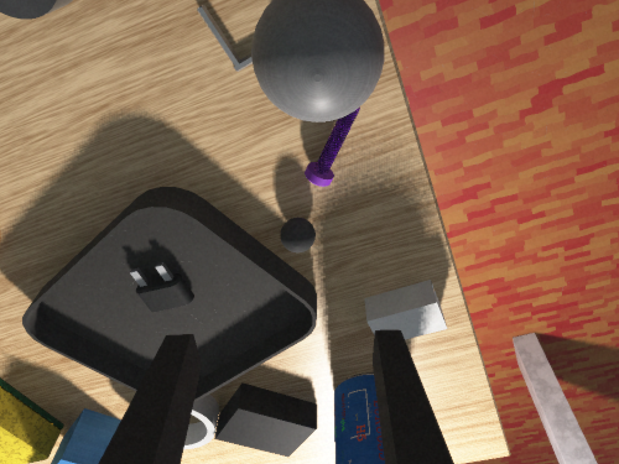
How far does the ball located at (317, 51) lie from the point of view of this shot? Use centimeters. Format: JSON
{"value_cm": 18}
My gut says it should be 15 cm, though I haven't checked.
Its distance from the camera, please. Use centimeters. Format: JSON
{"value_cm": 18}
